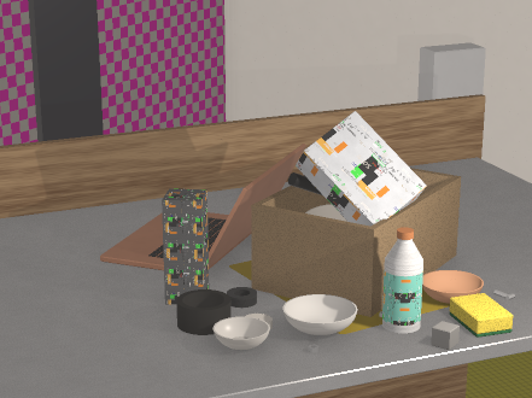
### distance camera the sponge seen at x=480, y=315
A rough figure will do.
2.3m

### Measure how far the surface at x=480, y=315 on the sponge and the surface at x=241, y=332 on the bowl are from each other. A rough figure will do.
0.4m

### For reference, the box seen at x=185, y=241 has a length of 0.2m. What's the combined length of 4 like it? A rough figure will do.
0.8m

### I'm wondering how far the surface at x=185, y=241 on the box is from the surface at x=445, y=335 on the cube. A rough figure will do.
0.5m

